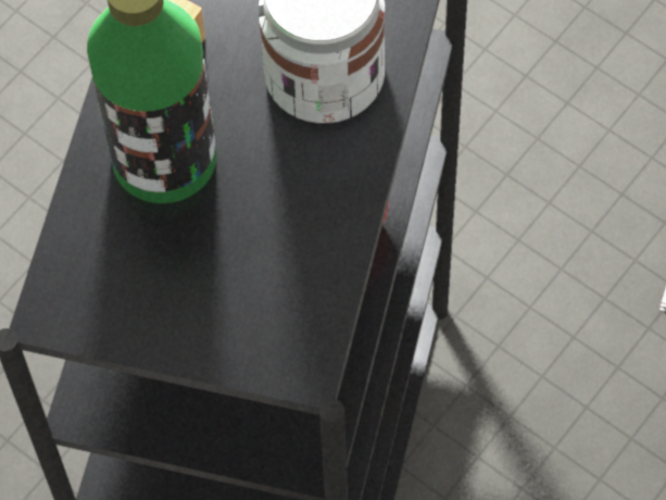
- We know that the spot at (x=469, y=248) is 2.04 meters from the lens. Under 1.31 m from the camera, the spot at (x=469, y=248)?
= no
